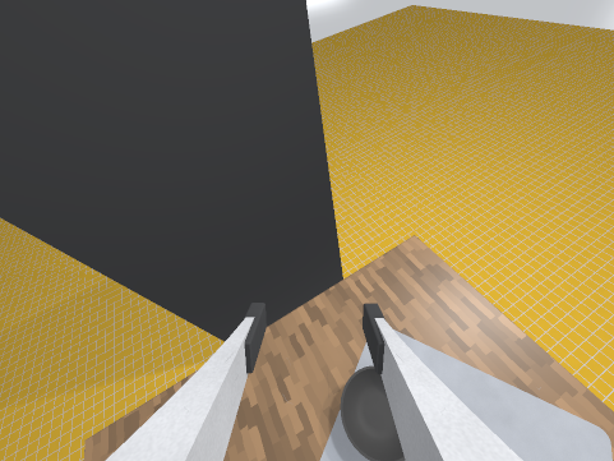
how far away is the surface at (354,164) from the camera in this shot ~79.5 in
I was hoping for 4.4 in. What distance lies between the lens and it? ~79.5 in
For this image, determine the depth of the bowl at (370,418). ~12 in
